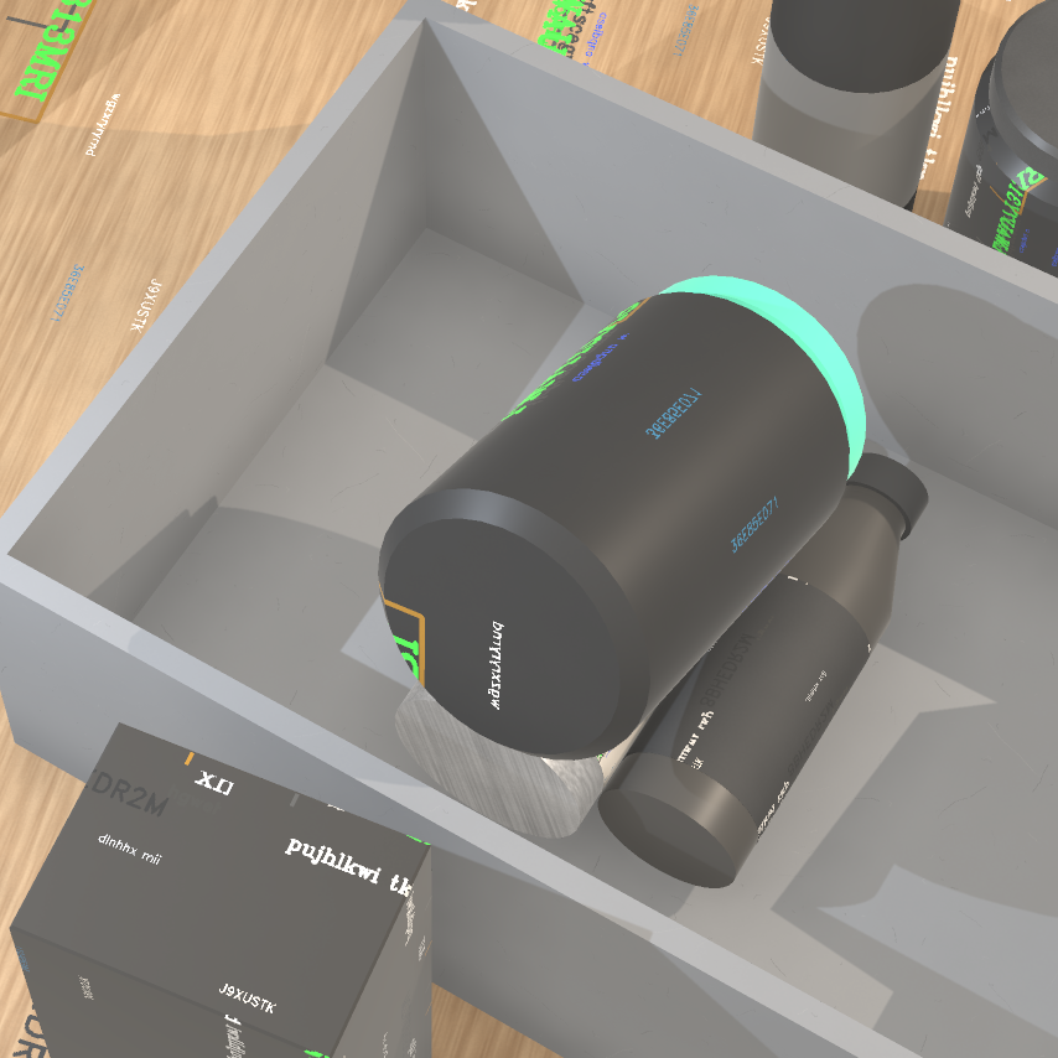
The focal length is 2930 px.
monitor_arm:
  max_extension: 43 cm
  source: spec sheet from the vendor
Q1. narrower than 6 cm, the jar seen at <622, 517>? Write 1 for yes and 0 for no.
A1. 0

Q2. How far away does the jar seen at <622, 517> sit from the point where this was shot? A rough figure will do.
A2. 80 cm

